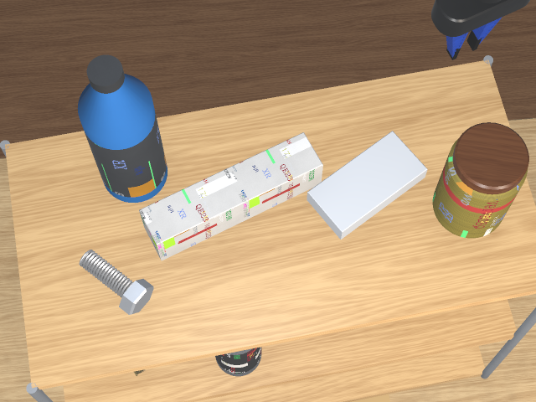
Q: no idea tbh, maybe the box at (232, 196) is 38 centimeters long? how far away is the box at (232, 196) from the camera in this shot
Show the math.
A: True size ≈ 18.2 cm
Edges: (149, 235), (318, 155)
Size in the image = √((318 - 149)² + (235 - 155)²) = 187 px
Focal length ≈ 1030 px
Distance = focal length × true size / size in the image = 1030 × 18.2 / 187 = 100.2 cm
